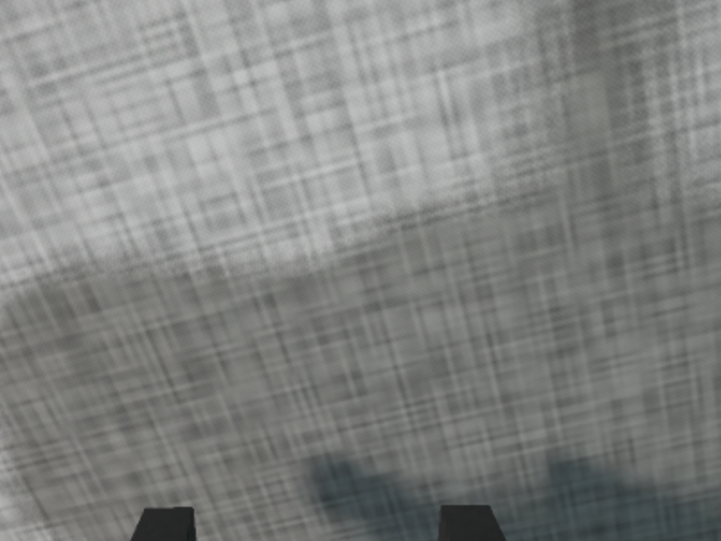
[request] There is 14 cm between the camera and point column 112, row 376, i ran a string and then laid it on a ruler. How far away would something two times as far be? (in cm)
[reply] 28 cm
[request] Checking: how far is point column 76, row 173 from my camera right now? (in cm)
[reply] 12.4 cm
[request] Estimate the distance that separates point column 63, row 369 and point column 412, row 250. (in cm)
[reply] 6.4 cm
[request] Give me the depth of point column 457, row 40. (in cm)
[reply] 11.8 cm
